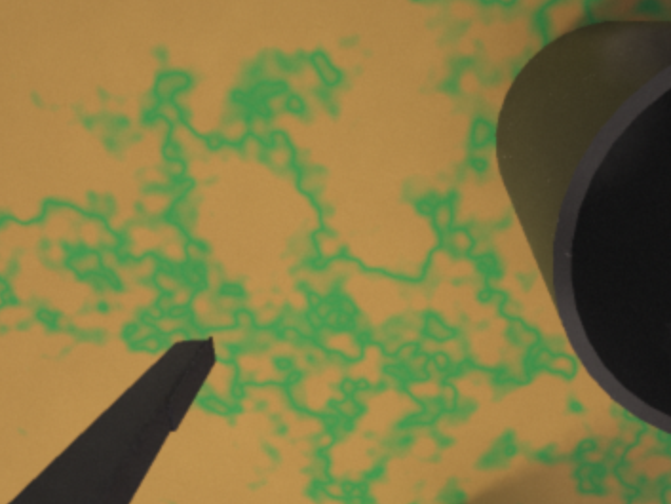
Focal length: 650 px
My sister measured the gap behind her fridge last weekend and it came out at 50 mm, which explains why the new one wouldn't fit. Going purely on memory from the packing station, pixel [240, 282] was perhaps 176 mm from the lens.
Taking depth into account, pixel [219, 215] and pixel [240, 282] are 24 mm apart.
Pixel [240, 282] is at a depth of 228 mm.
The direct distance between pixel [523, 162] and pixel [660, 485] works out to 162 mm.
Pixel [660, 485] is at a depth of 233 mm.
